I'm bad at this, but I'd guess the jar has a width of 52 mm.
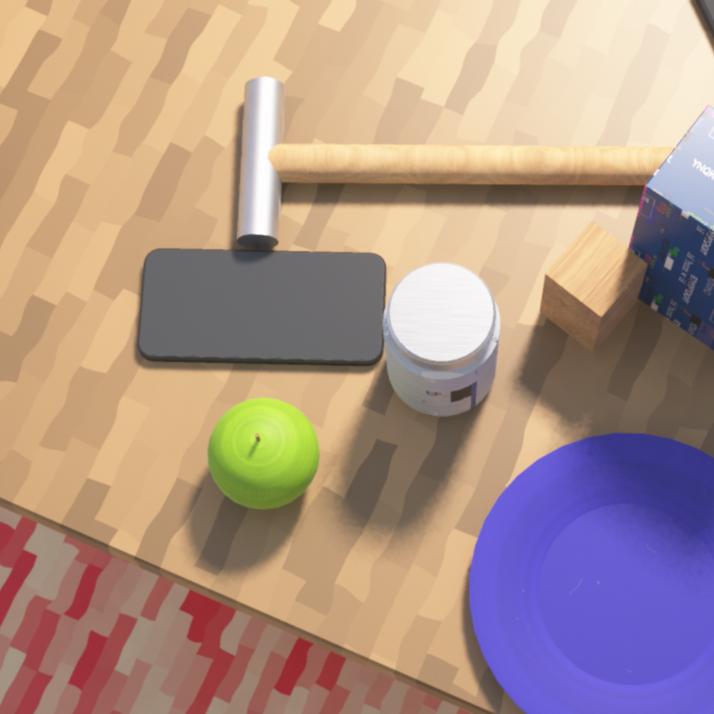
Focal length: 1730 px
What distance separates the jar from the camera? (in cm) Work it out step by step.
Physical size ≈ 6.6 cm
Endpoints: (384, 339), (498, 339)
Size in pixels = 498 - 384 = 114 px
Distance from the camera = focal length · physical size / size in pixels = 1730 · 6.6 / 114 = 100.2 cm
